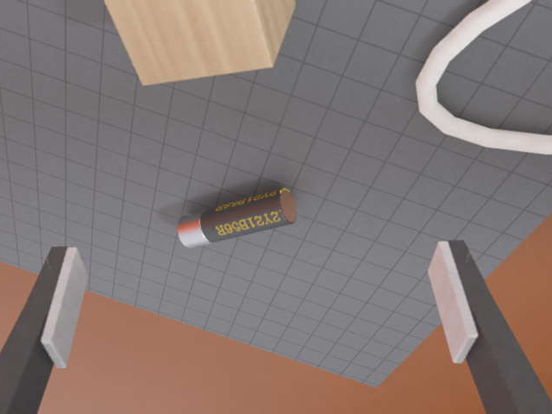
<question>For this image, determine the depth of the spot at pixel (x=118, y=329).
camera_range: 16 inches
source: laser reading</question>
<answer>16 inches.</answer>
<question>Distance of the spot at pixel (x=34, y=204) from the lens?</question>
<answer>About 12.5 inches.</answer>
